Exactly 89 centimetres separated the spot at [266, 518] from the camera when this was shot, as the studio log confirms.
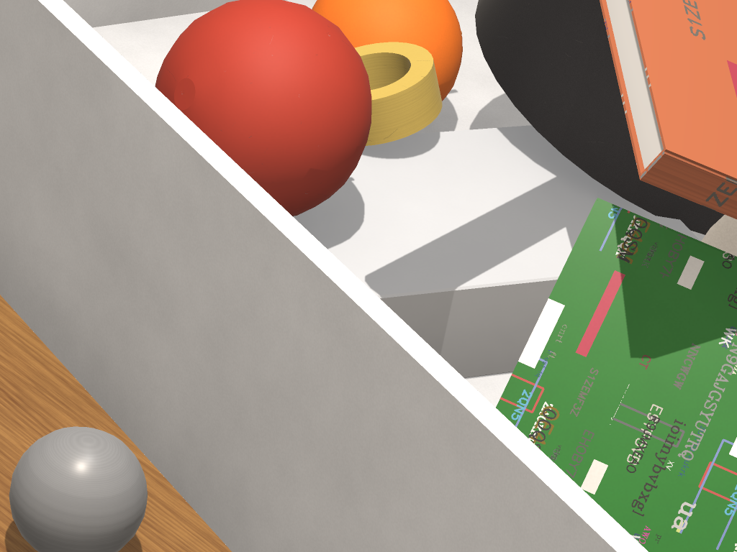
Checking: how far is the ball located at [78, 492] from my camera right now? 86 centimetres
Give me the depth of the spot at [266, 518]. 89 centimetres
